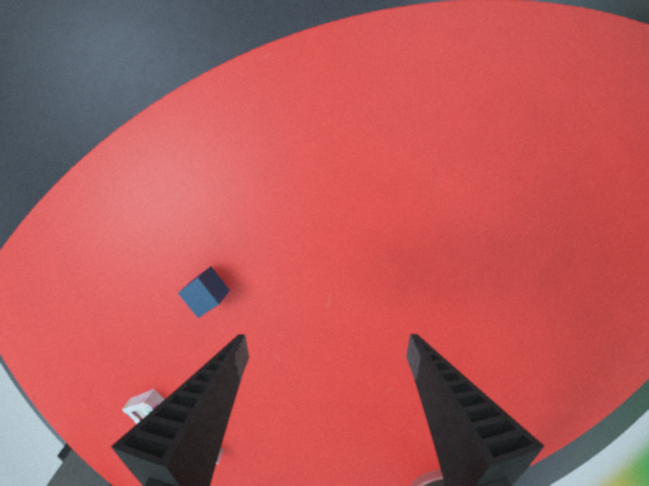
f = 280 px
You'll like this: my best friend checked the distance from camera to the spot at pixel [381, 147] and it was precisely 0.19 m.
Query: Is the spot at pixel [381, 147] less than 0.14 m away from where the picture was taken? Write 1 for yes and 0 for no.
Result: 0
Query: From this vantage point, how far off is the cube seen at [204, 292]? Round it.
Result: About 0.2 m.
